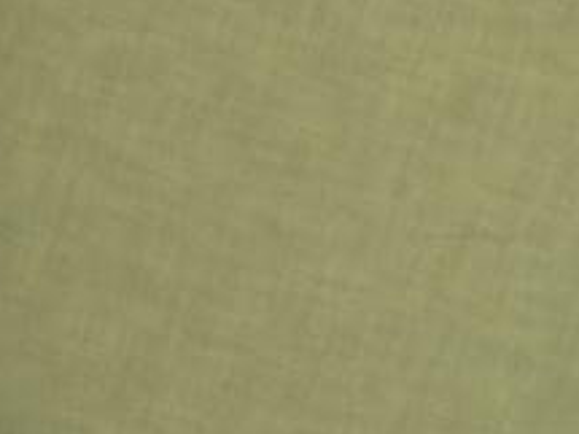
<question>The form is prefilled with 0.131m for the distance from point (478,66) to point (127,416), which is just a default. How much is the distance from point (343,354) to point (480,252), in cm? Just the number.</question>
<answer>6</answer>
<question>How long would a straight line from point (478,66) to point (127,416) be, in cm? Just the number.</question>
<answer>17.4</answer>
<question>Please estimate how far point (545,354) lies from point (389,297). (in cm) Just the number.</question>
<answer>6</answer>
